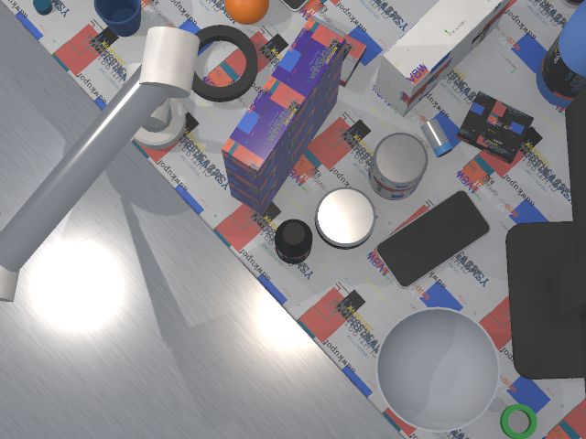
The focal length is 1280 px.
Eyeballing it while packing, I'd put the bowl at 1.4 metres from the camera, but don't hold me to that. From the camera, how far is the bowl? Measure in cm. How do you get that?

Actual size ≈ 16.6 cm
Opposite edges: (375, 369), (499, 369)
Size in the image = 499 - 375 = 124 px
Distance from the camera = focal length · actual size / size in the image = 1280 · 16.6 / 124 = 171.4 cm
